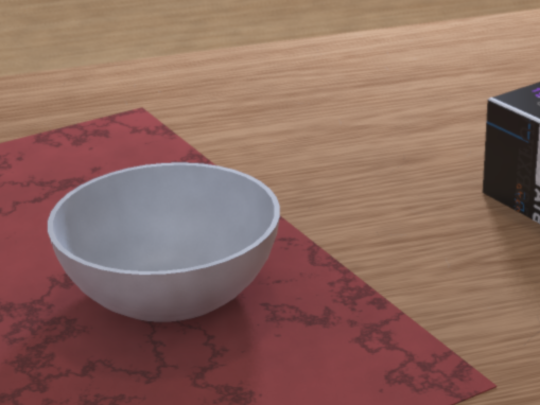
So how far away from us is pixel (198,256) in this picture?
734 mm
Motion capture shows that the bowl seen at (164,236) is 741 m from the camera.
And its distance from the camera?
It looks closer to 741 mm, so I'd double-check that 741 m.
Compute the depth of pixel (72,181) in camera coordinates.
841 mm
